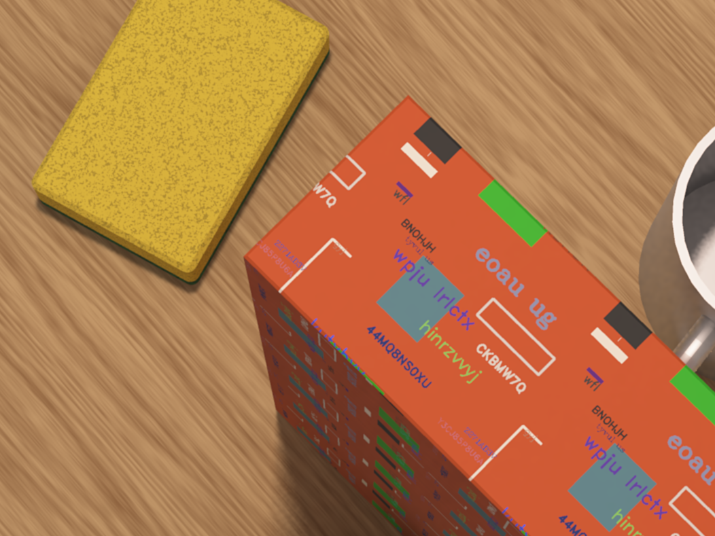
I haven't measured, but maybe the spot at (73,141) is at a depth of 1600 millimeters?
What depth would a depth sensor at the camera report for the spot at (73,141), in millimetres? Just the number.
1035
